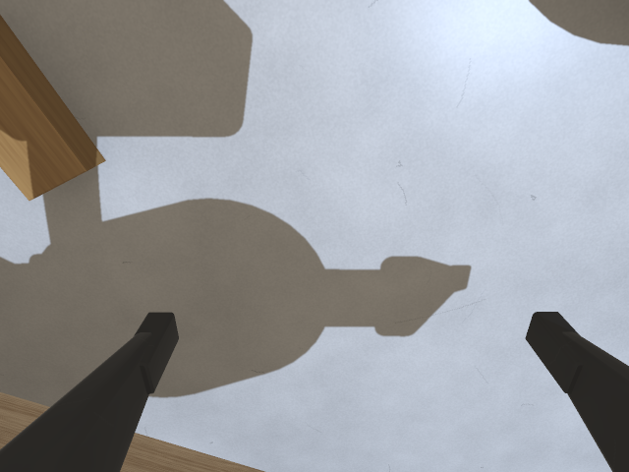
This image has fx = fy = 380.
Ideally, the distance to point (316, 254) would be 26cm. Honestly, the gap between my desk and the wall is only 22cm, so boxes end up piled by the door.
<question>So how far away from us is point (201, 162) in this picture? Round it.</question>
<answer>11cm.</answer>
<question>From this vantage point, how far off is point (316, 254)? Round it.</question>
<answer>Around 12cm.</answer>
